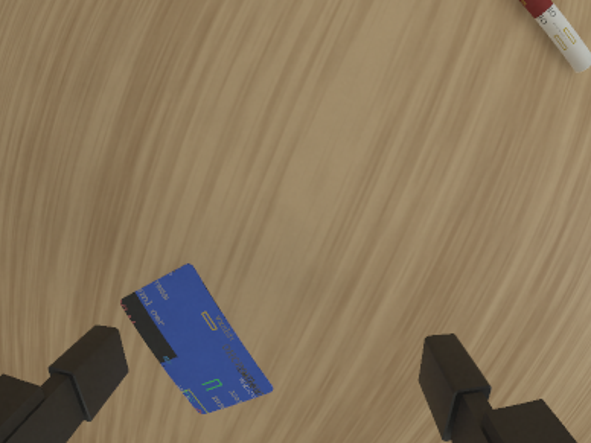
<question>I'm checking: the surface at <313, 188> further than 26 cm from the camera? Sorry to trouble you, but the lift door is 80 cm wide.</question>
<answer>no</answer>
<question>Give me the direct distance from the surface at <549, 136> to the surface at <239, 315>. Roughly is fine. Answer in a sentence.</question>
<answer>My estimate is 19 cm.</answer>
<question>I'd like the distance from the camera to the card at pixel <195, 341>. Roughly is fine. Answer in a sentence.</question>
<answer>The card at pixel <195, 341> sits about 18 cm away.</answer>
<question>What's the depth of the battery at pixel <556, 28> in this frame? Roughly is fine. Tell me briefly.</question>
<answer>13 cm.</answer>
